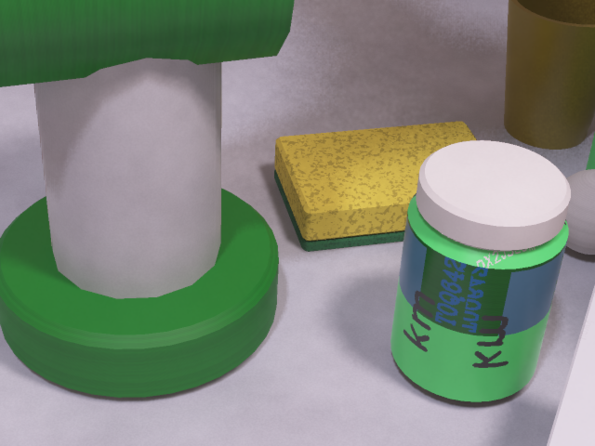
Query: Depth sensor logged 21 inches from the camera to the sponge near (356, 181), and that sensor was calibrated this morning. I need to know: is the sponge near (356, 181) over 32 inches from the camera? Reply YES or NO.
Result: NO
